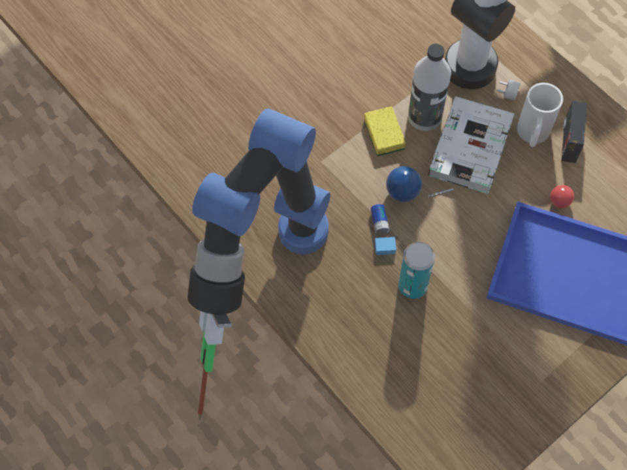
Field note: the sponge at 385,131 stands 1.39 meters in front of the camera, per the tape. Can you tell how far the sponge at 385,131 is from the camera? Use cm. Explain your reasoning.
Distance from the camera = 139.0 cm (from the question)
There's nothing to calculate: the depth is 139.0 cm.
